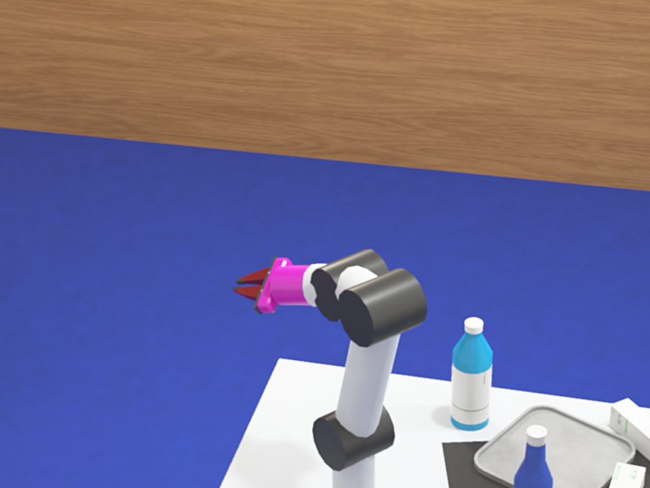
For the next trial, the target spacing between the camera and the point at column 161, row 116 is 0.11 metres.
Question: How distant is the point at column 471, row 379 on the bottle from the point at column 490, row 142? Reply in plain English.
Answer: The segment joining the point at column 471, row 379 on the bottle and the point at column 490, row 142 has a length of 2.41 metres.

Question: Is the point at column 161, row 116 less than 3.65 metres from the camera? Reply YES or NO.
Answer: NO

